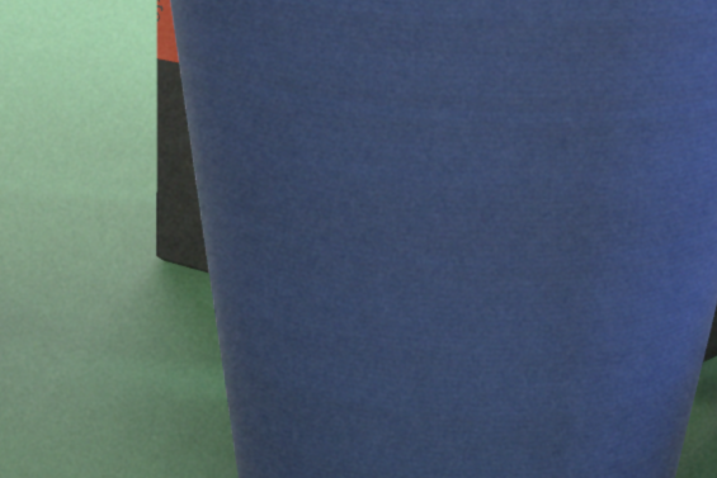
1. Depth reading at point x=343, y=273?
21.4 cm
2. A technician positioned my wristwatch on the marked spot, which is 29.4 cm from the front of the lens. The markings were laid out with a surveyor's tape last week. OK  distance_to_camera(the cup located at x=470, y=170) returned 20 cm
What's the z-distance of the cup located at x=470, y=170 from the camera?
20 cm
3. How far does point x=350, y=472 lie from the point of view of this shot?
21.7 cm
